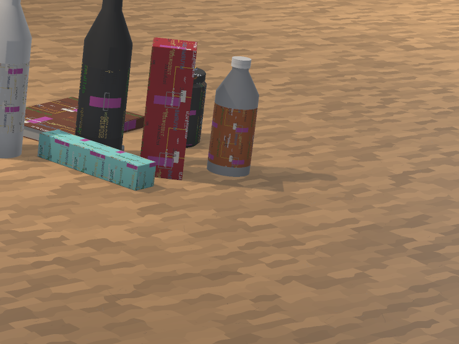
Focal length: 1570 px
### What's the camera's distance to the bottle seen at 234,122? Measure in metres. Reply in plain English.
2.43 metres.

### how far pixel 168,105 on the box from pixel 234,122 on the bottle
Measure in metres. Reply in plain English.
That's roughly 0.12 metres.

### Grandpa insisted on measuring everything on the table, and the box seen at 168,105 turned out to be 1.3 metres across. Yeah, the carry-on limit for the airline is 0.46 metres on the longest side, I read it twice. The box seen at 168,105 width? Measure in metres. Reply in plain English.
About 0.07 metres, going by the photo. Is 1.3 metres a typo?

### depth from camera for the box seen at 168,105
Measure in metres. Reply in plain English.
Around 2.38 metres.

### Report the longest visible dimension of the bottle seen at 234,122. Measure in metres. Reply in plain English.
around 0.19 metres

